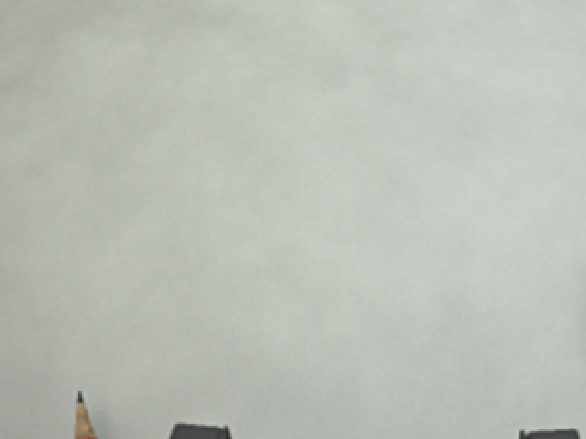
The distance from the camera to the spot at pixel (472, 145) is 20.7 cm.
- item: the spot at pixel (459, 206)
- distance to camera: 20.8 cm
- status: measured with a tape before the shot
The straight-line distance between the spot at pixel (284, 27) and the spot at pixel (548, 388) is 19 cm.
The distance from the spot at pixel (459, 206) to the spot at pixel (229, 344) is 9.3 cm.
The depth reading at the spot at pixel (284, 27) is 26.7 cm.
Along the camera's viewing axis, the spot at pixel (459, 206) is 20.8 cm out.
